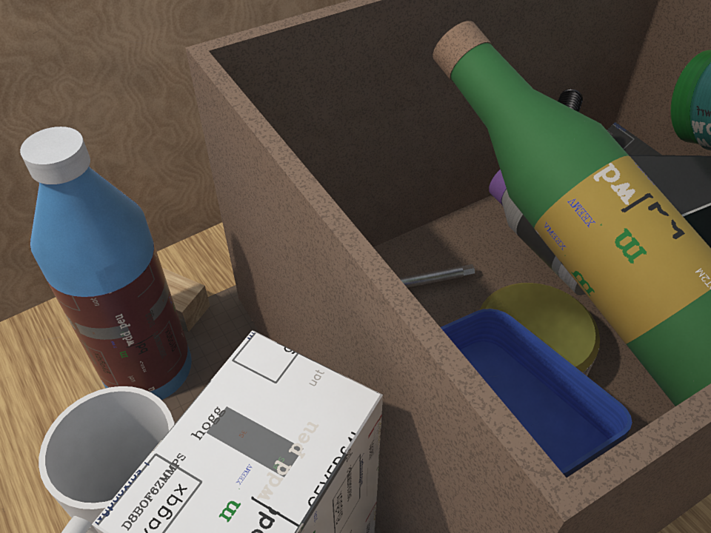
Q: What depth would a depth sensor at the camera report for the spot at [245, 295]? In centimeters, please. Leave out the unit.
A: 49.4
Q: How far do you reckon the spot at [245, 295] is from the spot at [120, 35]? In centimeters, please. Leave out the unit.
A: 45.4
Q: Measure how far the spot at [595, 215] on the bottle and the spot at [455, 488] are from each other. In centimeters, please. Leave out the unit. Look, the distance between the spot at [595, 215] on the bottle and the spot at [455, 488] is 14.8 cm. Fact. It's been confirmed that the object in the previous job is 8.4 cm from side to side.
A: 14.8
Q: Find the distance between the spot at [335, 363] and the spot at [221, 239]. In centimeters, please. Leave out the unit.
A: 26
